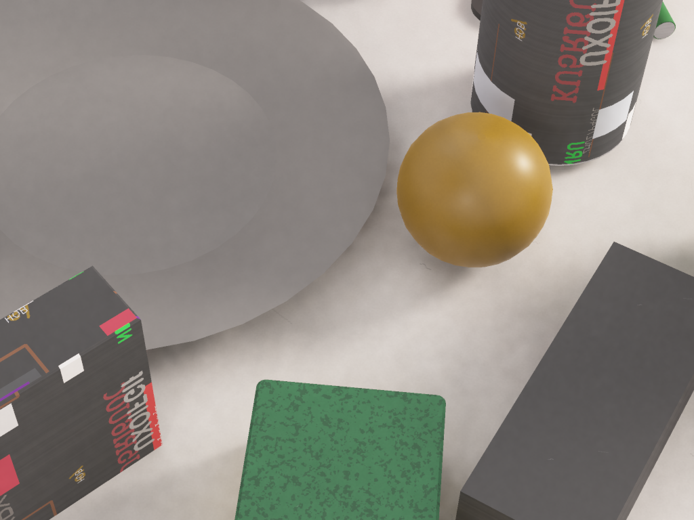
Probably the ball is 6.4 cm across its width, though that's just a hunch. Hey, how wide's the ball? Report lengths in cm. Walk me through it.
Depth: about 49.3 cm
Opposite edges: (405, 155), (543, 224)
Size in the image = sqrt((543 - 405)^2 + (224 - 155)^2) = 154 px
Focal length: about 1380 px
Real size = depth * size in the image / focal length = 49.3 * 154 / 1380 = 5.5 cm
